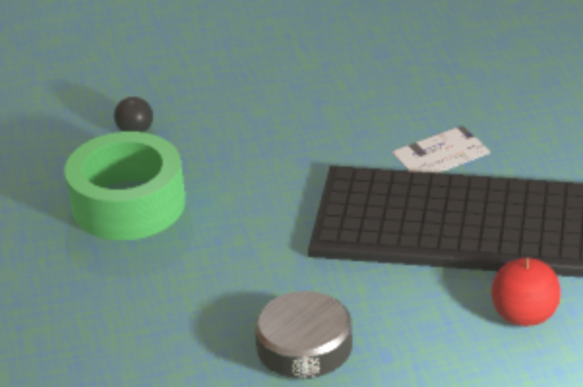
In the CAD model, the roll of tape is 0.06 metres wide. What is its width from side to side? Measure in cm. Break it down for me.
Actual size = 6.0 cm (your figure)
There's nothing to calculate: the width is 6.0 cm.
